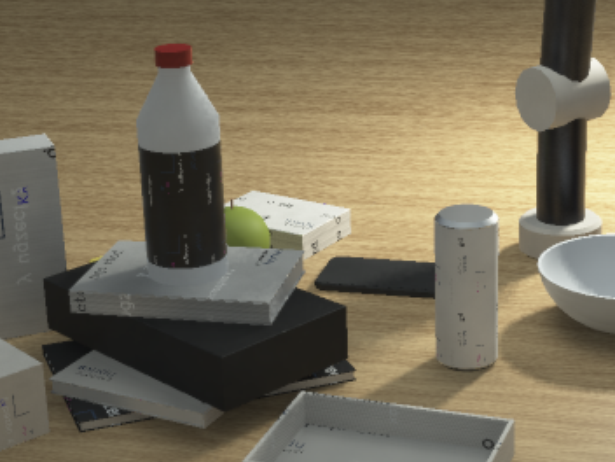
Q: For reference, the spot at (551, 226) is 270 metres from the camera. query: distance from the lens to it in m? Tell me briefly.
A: 270 metres can't be right. It looks like about 1.55 metres.
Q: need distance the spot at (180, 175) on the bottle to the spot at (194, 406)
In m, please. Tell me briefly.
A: Looks like 0.18 metres.
